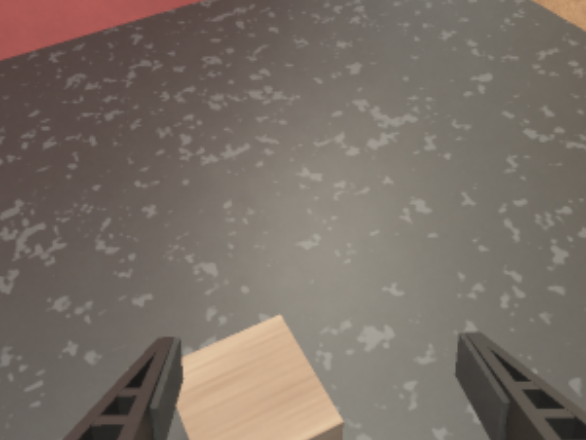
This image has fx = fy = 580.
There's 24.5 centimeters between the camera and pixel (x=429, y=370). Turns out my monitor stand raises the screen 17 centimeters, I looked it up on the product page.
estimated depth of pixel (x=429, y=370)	24.5 centimeters.
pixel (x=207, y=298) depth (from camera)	27.4 centimeters.
